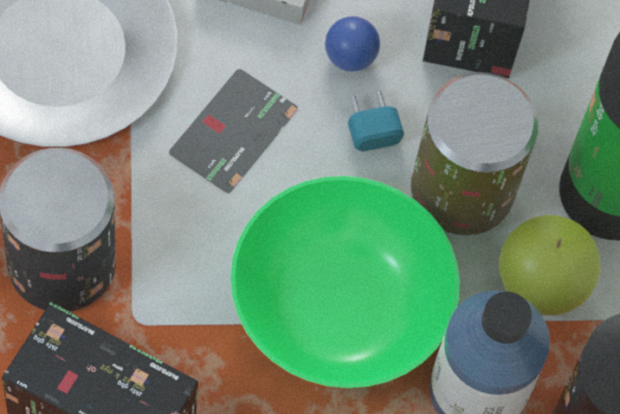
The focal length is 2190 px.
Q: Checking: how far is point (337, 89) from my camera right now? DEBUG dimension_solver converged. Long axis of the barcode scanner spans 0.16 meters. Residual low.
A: 1.58 meters.
